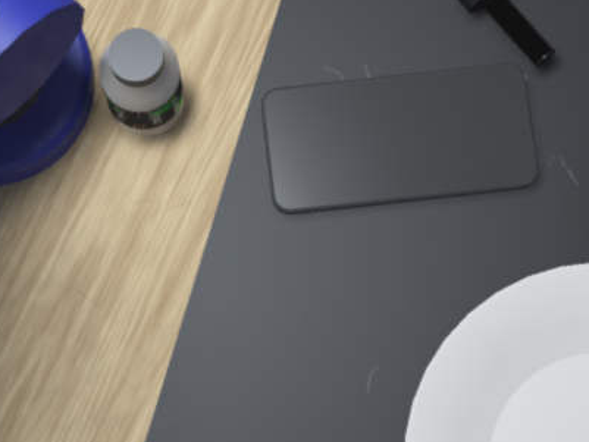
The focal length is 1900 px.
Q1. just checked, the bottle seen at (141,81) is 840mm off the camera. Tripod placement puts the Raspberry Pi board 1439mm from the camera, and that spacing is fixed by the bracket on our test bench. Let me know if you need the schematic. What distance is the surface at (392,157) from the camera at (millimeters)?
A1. 904

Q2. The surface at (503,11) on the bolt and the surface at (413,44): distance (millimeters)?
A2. 46

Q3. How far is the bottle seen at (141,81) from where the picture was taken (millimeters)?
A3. 840

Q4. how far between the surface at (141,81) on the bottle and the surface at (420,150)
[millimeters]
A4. 146

